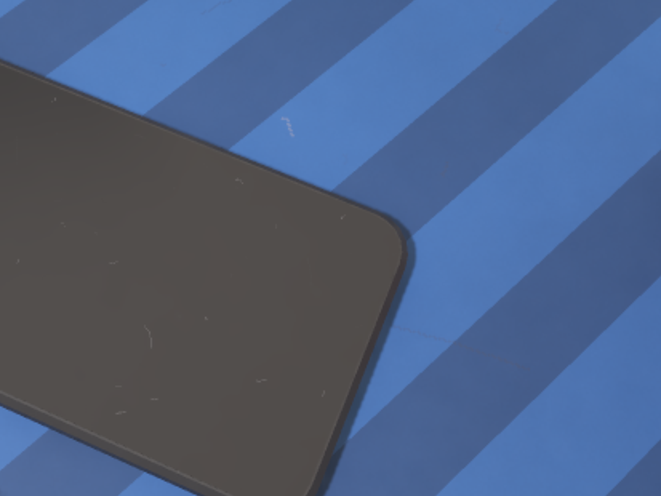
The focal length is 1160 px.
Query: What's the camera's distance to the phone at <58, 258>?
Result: Depth: 24 cm.
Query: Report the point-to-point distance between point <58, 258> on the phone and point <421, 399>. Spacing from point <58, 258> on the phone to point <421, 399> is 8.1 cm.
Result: Based on your figure, 8.1 cm.
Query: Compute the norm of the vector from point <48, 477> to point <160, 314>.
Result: I get 4 cm.
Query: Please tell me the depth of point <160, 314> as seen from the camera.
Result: It's 23.8 cm away.
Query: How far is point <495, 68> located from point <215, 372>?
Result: It comes to 10 cm.
